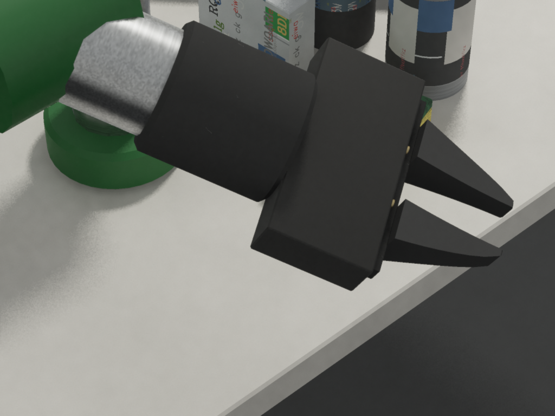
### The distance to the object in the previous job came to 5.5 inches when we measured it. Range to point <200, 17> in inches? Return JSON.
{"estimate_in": 50.6}

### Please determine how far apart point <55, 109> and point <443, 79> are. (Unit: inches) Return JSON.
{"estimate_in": 11.2}

